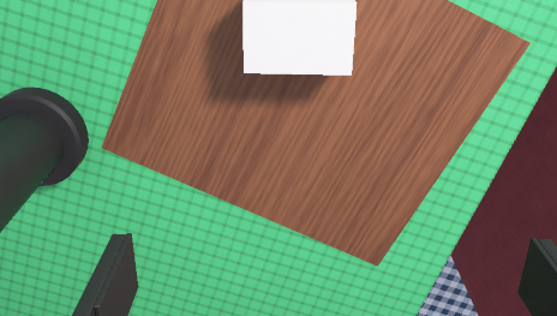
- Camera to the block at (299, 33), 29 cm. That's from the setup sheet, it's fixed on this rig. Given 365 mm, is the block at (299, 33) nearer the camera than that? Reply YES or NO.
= YES
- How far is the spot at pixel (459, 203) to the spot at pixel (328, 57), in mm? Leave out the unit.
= 155
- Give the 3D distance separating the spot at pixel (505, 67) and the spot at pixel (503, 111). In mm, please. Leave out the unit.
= 29
